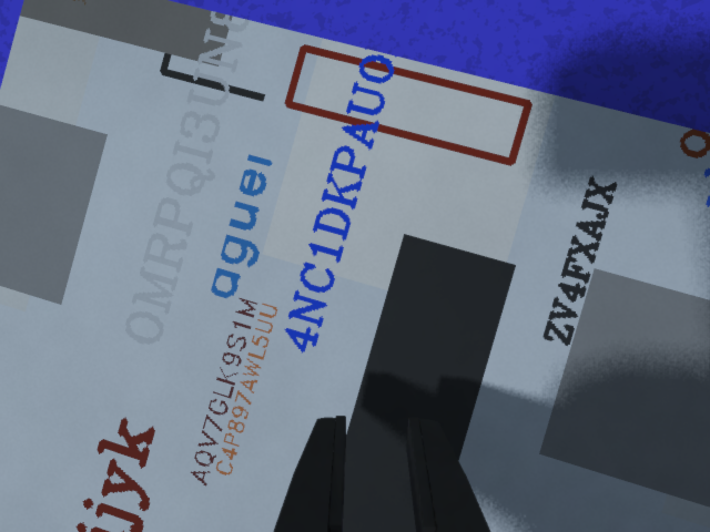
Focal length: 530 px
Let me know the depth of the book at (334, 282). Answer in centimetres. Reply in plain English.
The distance between the lens and the book at (334, 282) is 13 cm.
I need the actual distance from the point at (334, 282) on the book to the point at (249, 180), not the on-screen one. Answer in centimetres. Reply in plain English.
In the real scene, the point at (334, 282) on the book and the point at (249, 180) are separated by 3.3 cm, point to point.
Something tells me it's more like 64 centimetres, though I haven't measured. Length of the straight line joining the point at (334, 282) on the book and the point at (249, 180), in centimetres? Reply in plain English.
The point at (334, 282) on the book and the point at (249, 180) are 3.3 cm apart.
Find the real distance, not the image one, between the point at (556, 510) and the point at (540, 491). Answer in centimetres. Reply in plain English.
As the crow flies, the point at (556, 510) to the point at (540, 491) is 0.6 cm.
